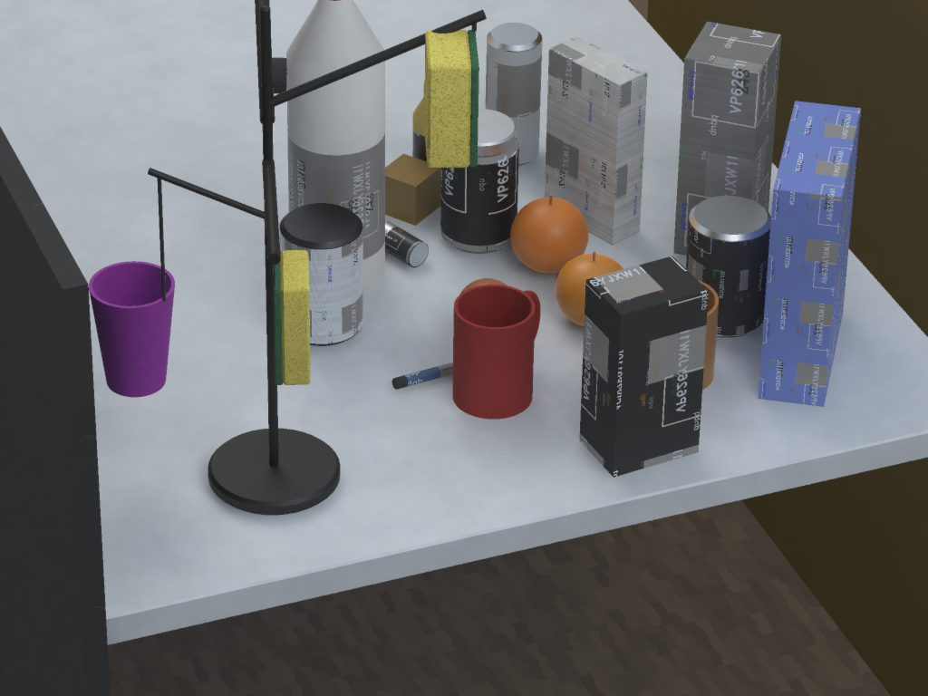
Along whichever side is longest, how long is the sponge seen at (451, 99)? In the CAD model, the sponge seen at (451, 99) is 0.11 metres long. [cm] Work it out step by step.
True span = 11.0 cm (your figure)
There's nothing to calculate: the length is 11.0 cm.
